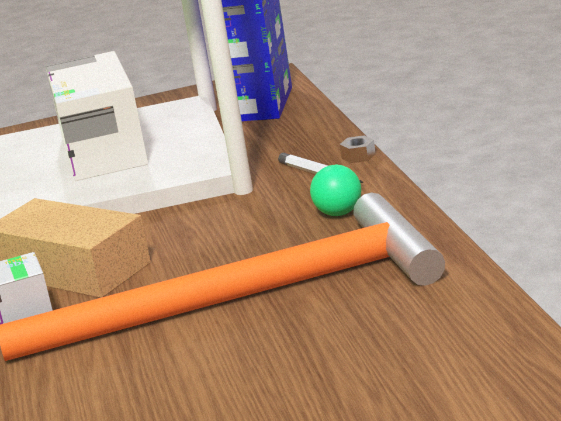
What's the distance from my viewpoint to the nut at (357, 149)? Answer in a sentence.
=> The depth is 1062 mm.
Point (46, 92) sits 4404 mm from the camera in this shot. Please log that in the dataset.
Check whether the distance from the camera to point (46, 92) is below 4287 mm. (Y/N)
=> N
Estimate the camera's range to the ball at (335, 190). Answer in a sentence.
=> The depth is 1022 mm.
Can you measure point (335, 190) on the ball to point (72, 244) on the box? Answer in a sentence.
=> It comes to 218 mm.
